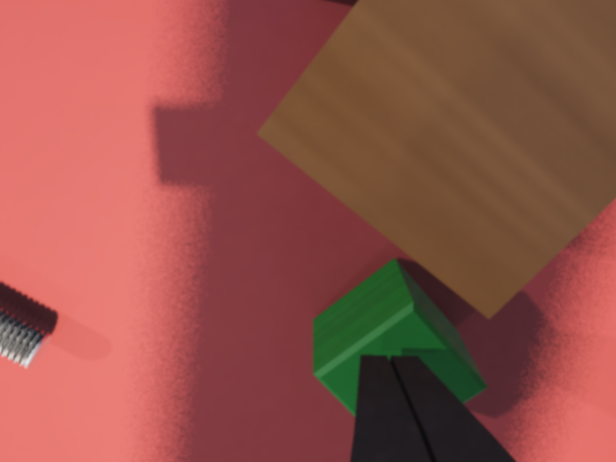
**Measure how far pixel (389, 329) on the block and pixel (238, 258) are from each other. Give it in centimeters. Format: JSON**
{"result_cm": 5.2}

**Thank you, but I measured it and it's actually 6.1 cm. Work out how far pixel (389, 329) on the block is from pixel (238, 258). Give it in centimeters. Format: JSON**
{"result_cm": 6.1}

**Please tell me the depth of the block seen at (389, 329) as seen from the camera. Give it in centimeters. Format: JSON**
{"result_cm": 13.8}

